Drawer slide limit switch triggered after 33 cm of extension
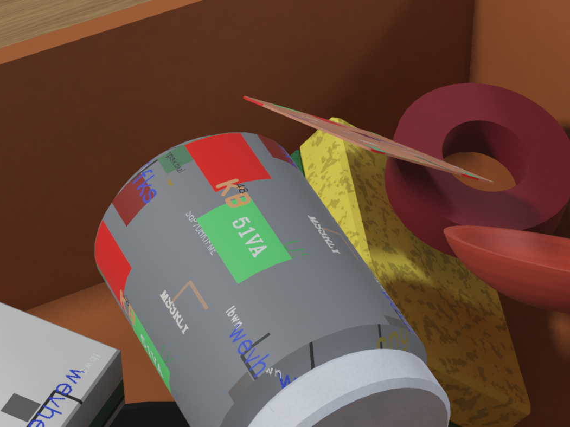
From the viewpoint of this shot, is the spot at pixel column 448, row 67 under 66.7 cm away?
no

